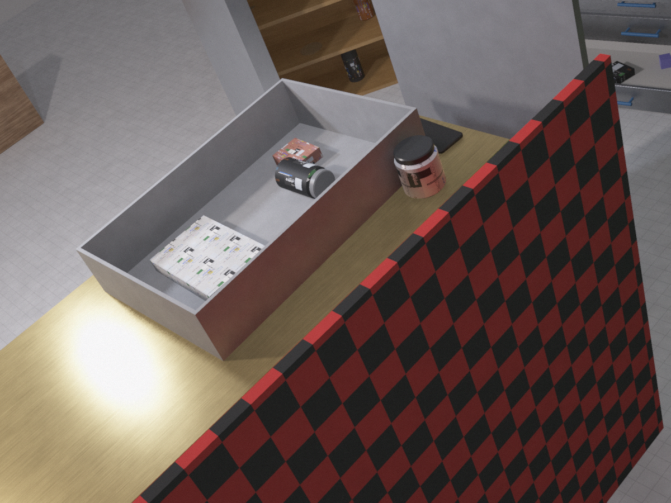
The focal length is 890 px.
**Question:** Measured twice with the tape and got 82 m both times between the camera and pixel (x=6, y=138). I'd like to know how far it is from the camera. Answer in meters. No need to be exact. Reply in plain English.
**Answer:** It looks closer to 4.3 m, so I'd double-check that 82 m.

